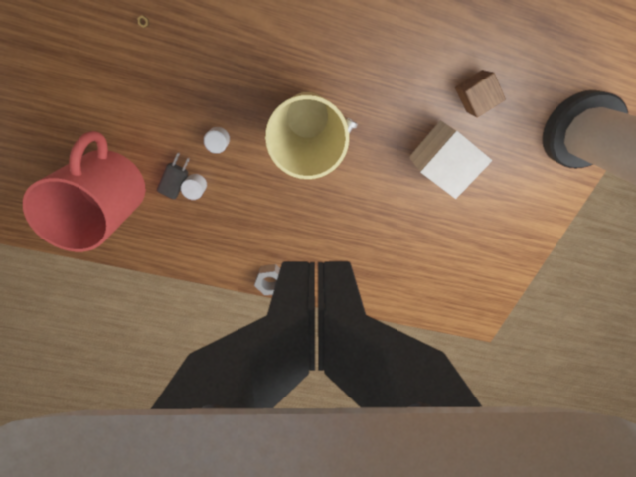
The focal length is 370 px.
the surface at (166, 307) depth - 1.51 meters
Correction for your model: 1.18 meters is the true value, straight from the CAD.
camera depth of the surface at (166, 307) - 1.18 meters
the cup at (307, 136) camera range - 0.35 meters
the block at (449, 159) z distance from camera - 0.32 meters
